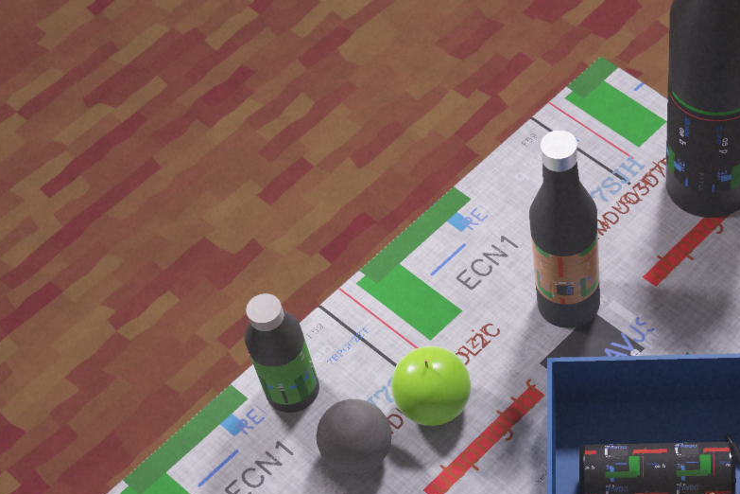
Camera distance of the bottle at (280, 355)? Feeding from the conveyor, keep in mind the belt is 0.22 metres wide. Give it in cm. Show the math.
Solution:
True size ~ 5.0 cm
Endpoints: (252, 363), (305, 343)
Apparent size = sqrt((305 - 252)**2 + (363 - 343)**2) = 57 px
Focal length ~ 1620 px
Depth = focal length * true size / apparent size = 1620 * 5.0 / 57 = 142.1 cm
